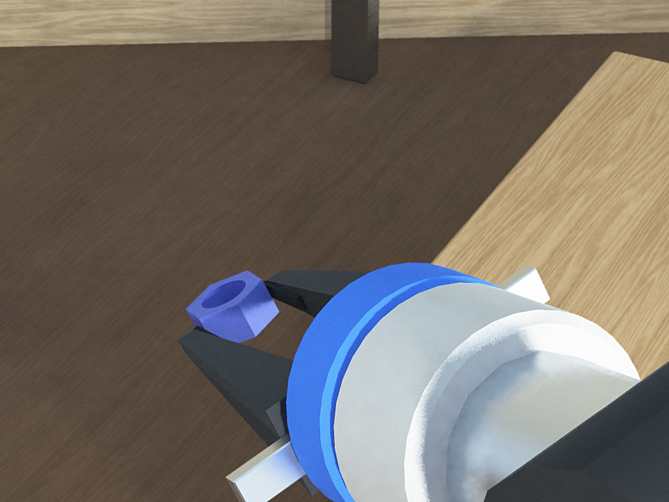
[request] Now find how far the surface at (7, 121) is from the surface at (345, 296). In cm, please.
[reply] 217.6 centimetres
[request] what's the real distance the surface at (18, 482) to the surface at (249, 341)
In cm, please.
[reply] 33.7 centimetres
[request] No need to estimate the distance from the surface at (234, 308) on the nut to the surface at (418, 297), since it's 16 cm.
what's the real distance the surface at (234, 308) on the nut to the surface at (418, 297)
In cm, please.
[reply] 16 centimetres
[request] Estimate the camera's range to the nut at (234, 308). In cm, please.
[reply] 75.2 centimetres
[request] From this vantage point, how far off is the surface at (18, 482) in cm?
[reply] 225.2 centimetres
